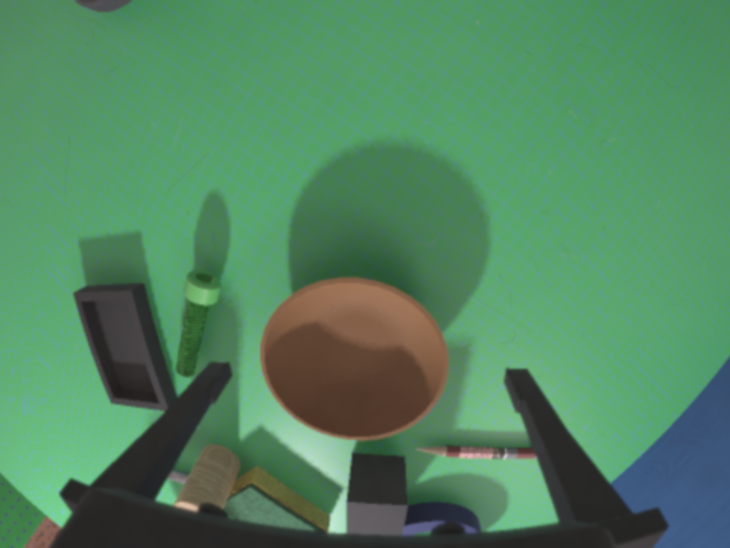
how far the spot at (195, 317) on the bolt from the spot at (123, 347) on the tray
3.9 inches.

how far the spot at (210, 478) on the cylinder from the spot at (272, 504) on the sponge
2.4 inches.

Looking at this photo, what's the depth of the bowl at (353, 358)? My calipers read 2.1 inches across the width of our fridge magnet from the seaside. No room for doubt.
10.2 inches.

